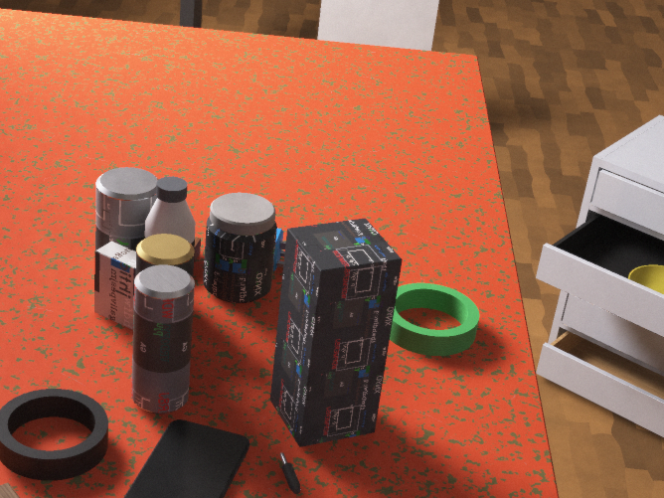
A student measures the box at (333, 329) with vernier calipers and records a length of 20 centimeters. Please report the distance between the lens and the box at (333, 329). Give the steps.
Physical span: about 20.0 cm (your figure)
Edge pixels: (324, 441), (347, 220)
Span in pixels = sqrt((347 - 324)^2 + (441 - 220)^2) = 222 px
Focal length: about 1290 px
Depth = focal length * physical span / span in pixels = 1290 * 20.0 / 222 = 116.2 cm
